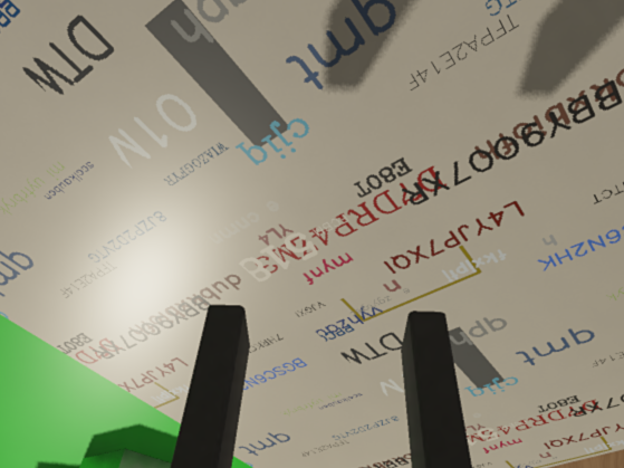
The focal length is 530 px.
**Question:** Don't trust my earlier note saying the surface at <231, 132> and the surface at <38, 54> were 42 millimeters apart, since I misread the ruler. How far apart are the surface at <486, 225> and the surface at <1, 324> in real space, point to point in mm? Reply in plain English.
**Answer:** roughly 145 mm

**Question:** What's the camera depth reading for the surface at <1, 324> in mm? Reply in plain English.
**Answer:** I'd estimate 164 mm.

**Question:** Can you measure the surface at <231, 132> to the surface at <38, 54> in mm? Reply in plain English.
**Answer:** 40 mm or so.

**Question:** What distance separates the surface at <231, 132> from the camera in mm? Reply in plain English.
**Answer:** Around 114 mm.

